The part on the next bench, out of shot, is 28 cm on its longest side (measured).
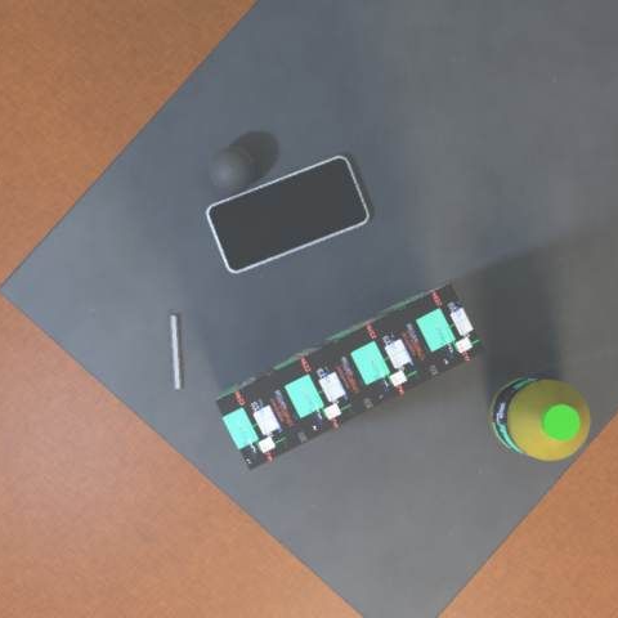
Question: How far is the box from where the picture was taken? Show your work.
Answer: Physical span ≈ 19.8 cm
Edges: (232, 433), (465, 315)
Span in pixels = √((465 − 232)² + (433 − 315)²) = 261 px
Focal length ≈ 1530 px
Depth = focal length × physical span / span in pixels = 1530 × 19.8 / 261 = 116.1 cm
